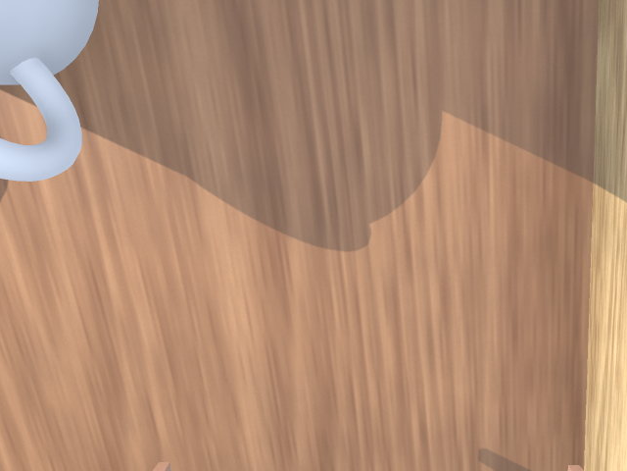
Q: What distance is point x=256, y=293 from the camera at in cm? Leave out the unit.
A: 21.8
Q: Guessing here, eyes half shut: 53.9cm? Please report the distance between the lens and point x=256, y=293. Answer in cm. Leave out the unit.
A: 21.8
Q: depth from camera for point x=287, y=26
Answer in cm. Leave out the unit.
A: 18.7
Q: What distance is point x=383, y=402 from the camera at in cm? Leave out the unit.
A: 23.1
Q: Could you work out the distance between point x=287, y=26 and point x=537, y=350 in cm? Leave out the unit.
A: 17.4
